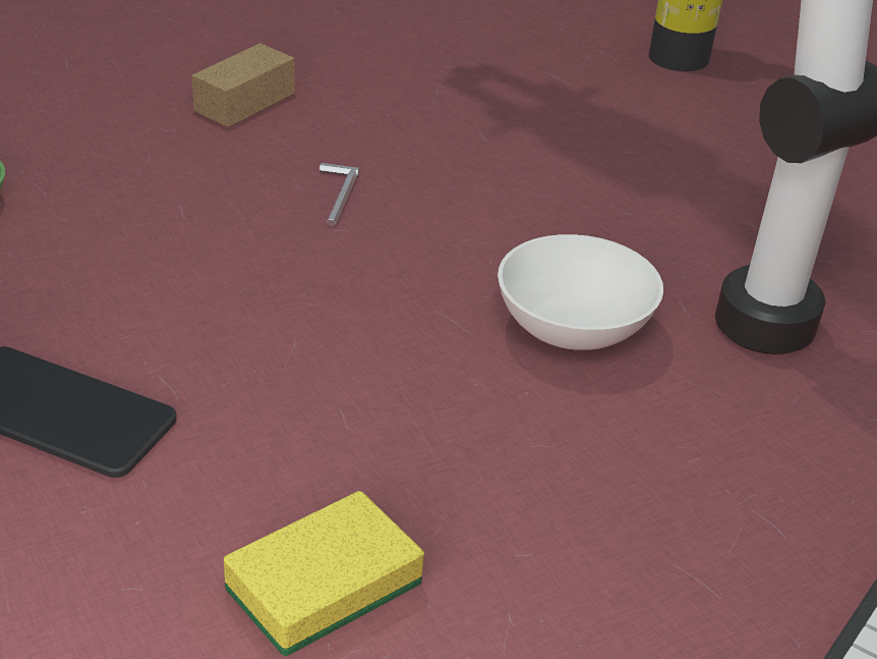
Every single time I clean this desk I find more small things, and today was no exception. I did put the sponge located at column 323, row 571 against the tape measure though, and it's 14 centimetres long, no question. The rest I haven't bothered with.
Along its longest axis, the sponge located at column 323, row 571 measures 14 centimetres.
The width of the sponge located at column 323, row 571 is 9 centimetres.
